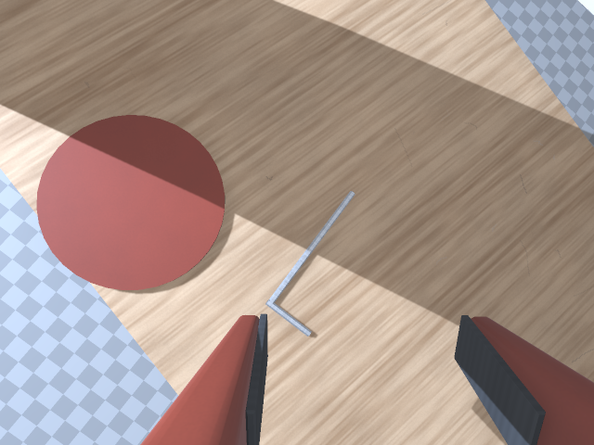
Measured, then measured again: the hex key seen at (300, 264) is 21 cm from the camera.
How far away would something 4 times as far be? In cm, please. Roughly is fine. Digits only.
84
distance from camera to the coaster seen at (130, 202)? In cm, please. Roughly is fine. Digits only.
20
